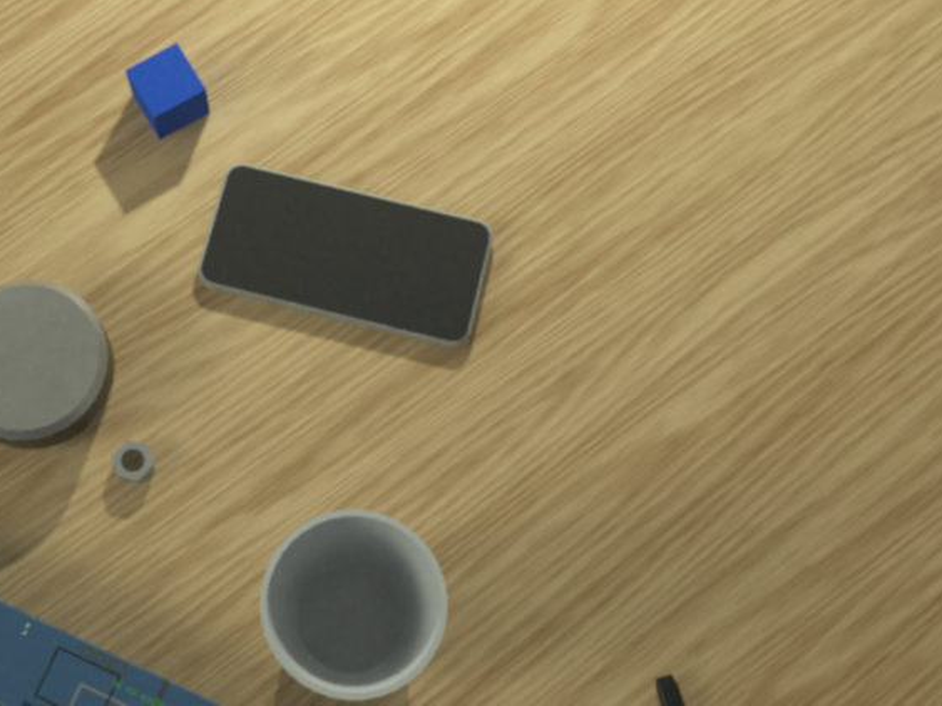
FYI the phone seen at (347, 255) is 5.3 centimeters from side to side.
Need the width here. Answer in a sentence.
In reality, the phone seen at (347, 255) is 5.3 centimeters wide.

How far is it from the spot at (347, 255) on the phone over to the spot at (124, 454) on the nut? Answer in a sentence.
Between the spot at (347, 255) on the phone and the spot at (124, 454) on the nut, the distance is 11.4 centimeters.

